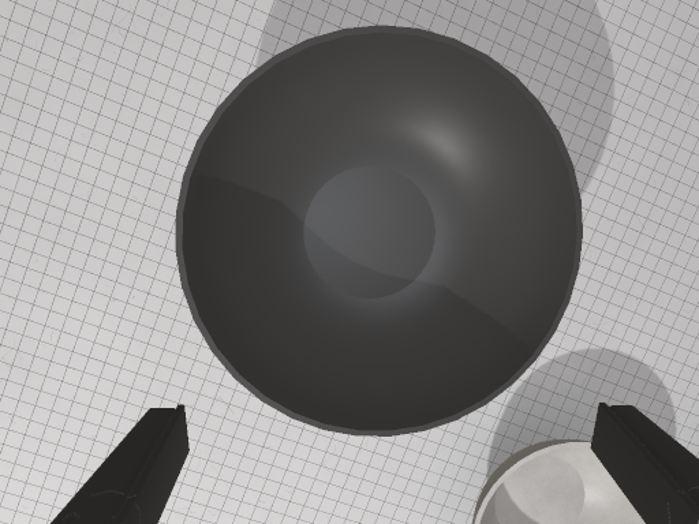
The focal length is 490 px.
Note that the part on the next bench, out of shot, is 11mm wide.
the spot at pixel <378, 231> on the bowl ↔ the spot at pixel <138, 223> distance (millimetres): 134
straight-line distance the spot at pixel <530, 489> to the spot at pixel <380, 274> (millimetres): 168
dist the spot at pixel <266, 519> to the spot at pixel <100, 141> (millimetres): 240
